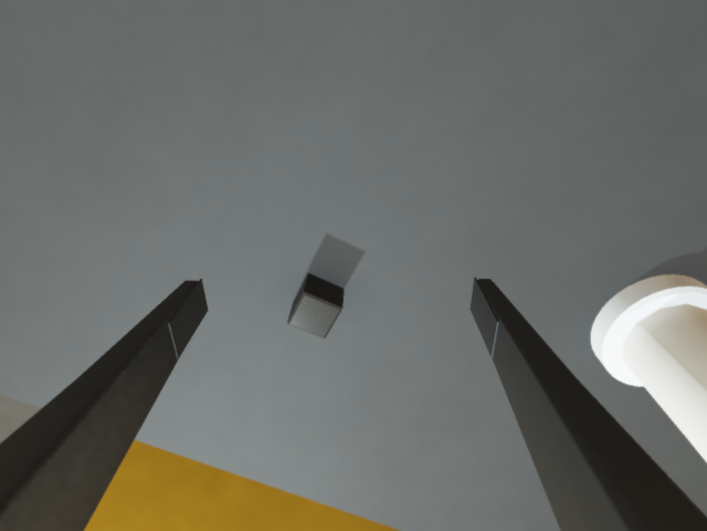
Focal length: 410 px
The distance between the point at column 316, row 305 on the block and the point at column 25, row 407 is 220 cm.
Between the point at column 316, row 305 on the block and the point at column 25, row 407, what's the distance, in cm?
220 cm
